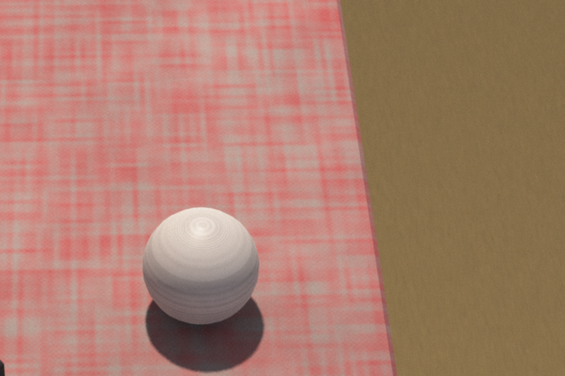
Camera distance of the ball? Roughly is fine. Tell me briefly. The camera sees the ball at a depth of 72 cm.
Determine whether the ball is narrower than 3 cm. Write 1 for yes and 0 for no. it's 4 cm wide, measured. 0
